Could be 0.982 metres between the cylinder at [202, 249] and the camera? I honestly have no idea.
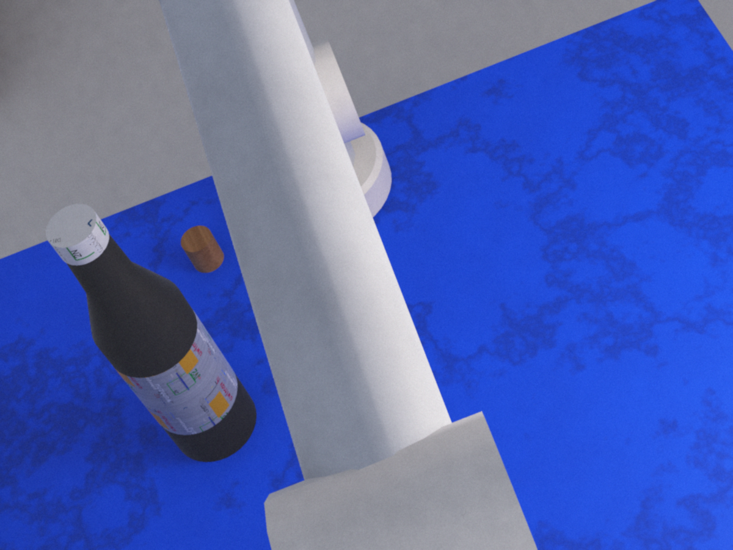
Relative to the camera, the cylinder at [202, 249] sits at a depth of 0.952 metres.
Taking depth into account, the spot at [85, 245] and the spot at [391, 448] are 0.328 metres apart.
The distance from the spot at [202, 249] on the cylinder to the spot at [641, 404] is 0.337 metres.
